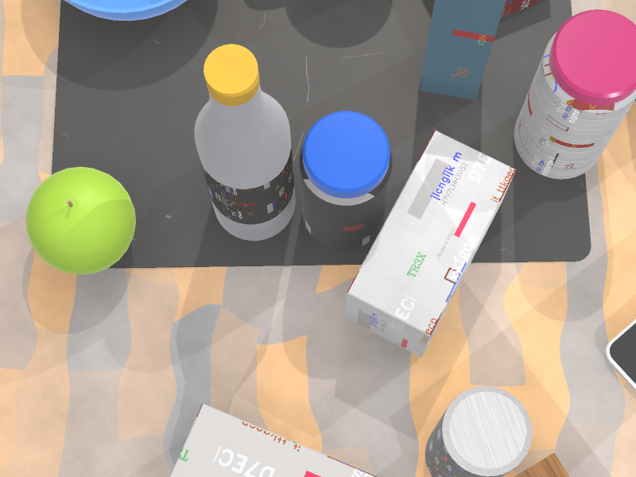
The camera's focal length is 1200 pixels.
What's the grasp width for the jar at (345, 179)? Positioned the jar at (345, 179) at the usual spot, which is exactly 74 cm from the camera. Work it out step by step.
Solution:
Distance = 74.0 cm (from the question)
Edges: (300, 180), (389, 180)
Size in pixels = 389 - 300 = 89 px
True size = distance × size in pixels / focal length = 74.0 × 89 / 1200 = 5.5 cm
